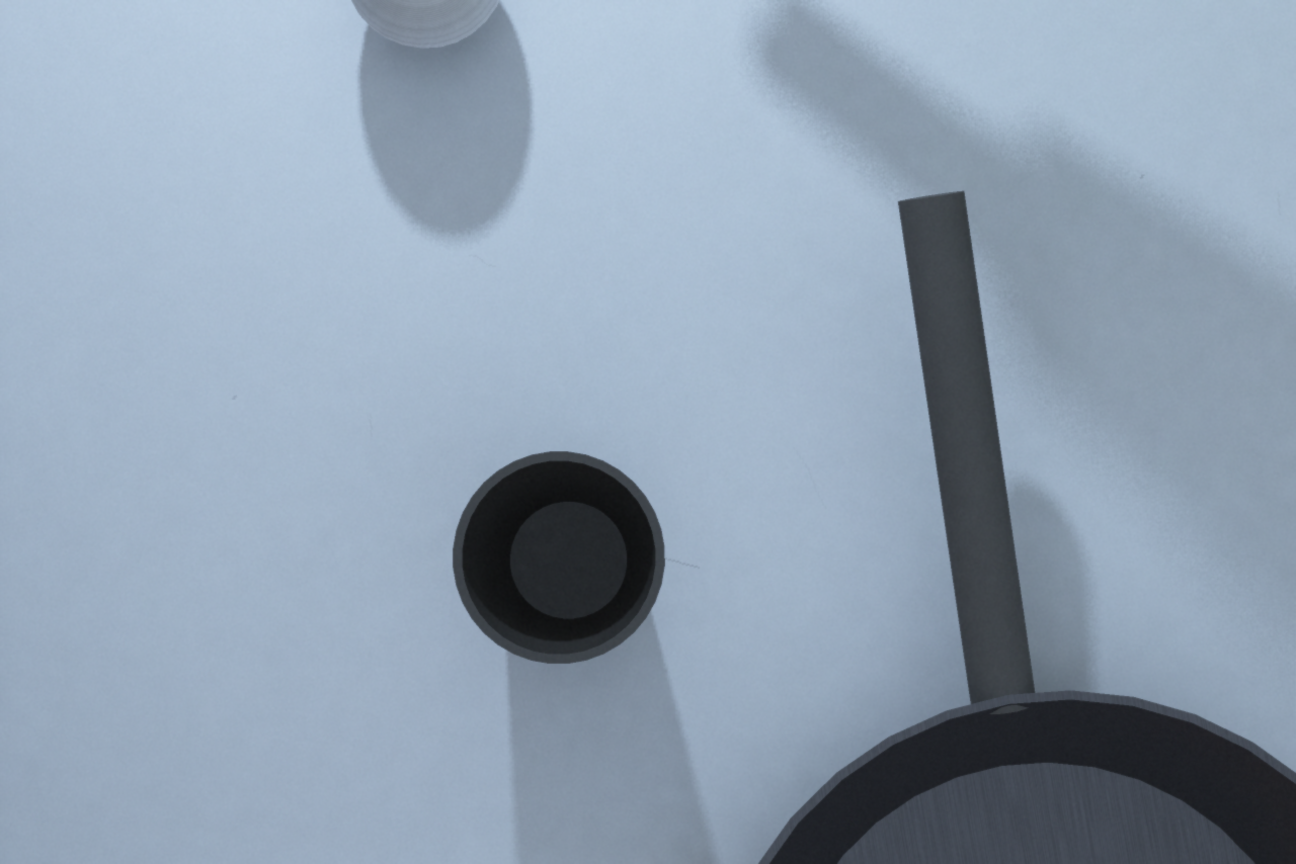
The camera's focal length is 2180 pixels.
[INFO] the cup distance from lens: 76.3 centimetres
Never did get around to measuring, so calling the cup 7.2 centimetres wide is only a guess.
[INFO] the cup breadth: 6.7 centimetres
